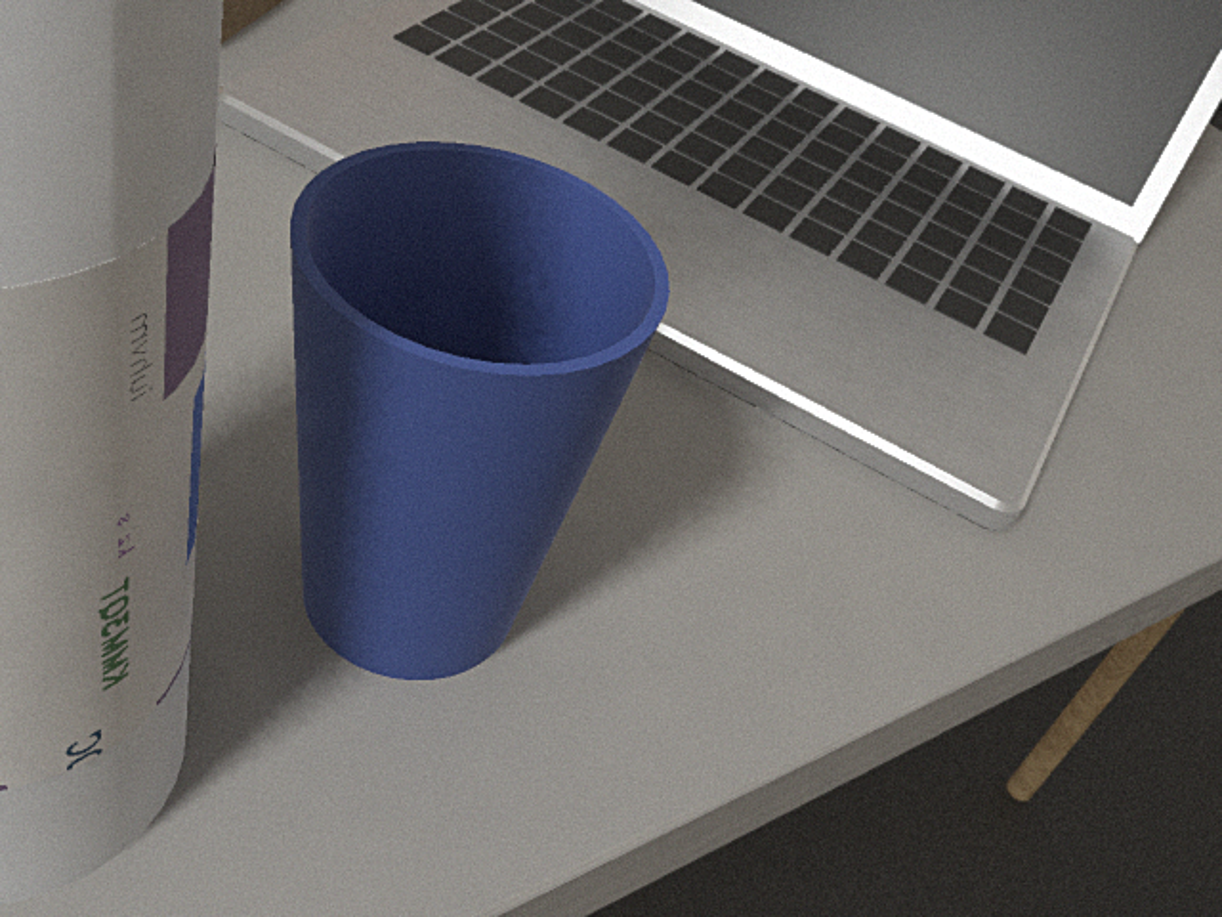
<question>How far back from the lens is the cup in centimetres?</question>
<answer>25.7cm.</answer>
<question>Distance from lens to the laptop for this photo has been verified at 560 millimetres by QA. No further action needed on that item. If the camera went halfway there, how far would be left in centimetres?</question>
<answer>That would be 28cm.</answer>
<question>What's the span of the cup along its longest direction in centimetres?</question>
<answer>13cm end to end.</answer>
